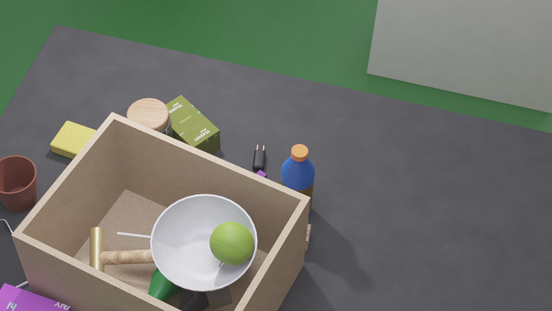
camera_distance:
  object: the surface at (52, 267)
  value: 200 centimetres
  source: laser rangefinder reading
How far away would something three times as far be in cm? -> 600 centimeters
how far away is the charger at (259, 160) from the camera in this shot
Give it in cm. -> 245 centimeters
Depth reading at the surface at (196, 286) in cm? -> 202 centimeters
